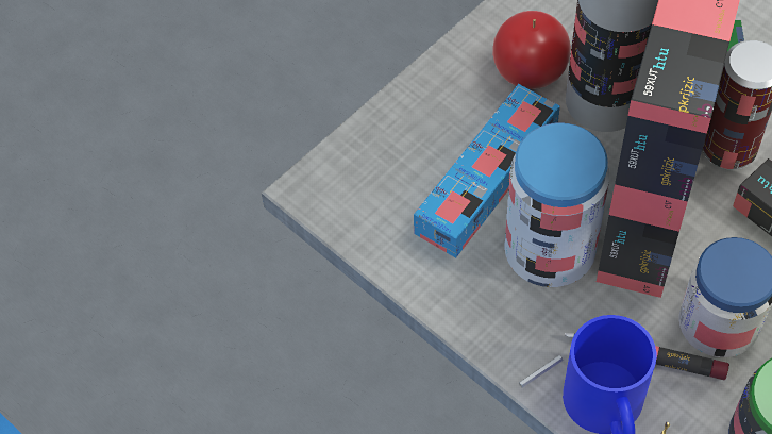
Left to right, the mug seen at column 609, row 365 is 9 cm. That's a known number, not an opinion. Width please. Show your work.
Real size = 9.0 cm, as given
Answer: 9.0 cm
